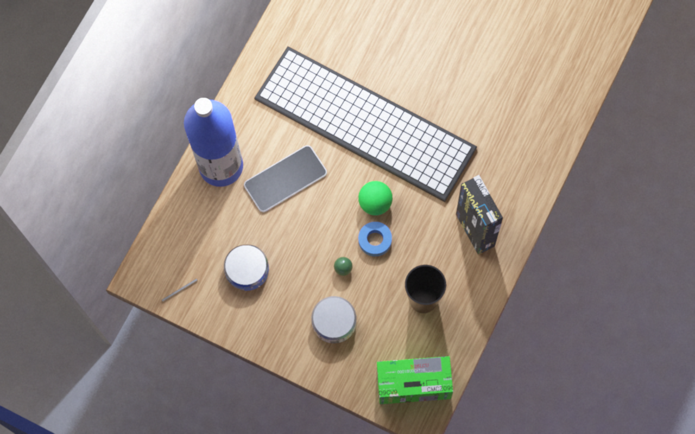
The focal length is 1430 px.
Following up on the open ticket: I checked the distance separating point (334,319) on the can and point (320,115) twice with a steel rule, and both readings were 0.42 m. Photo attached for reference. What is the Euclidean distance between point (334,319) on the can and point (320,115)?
0.42 m
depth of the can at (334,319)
2.68 m
